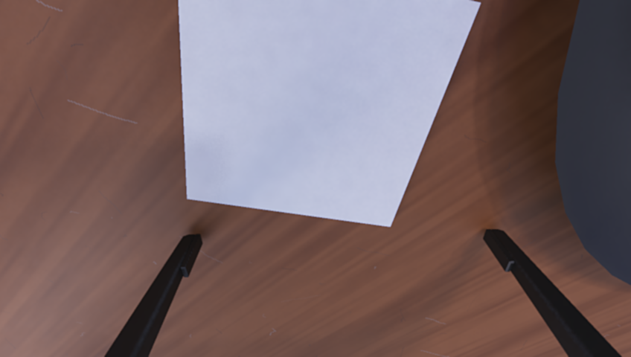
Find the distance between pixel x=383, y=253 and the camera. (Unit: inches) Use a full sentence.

Pixel x=383, y=253 has a depth from the camera of 4.8 inches.

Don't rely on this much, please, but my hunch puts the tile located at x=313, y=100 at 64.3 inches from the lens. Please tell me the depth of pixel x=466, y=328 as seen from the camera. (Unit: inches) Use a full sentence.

Pixel x=466, y=328 sits 5.9 inches from the camera.

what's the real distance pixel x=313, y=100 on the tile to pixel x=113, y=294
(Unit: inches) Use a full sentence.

Measured point to point, pixel x=313, y=100 on the tile and pixel x=113, y=294 are 4.8 inches apart.

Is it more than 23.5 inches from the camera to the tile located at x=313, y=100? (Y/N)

N

